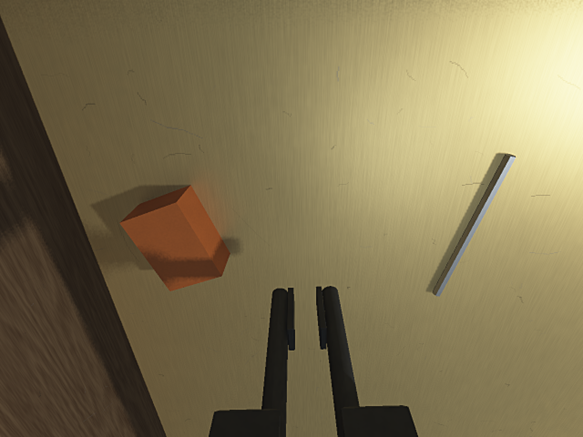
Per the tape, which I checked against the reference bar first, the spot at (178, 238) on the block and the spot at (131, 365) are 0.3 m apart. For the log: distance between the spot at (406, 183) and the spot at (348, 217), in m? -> The vector from the spot at (406, 183) to the spot at (348, 217) has a length of 0.026 m.
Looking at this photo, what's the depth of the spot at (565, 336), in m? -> Along the camera's viewing axis, the spot at (565, 336) is 0.155 m out.
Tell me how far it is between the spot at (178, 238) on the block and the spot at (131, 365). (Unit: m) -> Going straight from the spot at (178, 238) on the block to the spot at (131, 365) covers 0.3 m.
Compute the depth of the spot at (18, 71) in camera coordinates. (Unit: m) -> The scene depth at the spot at (18, 71) is 0.206 m.
